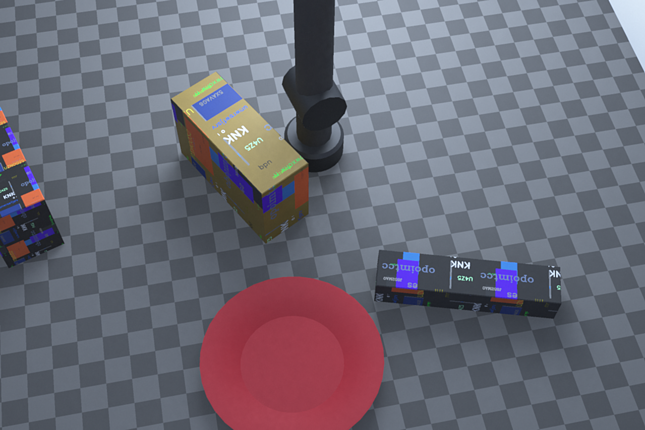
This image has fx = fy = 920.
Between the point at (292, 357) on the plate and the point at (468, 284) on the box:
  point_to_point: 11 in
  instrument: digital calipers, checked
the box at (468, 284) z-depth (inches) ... 53
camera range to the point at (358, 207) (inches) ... 58
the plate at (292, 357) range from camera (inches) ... 53
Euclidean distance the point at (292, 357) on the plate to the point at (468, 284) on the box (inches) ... 11
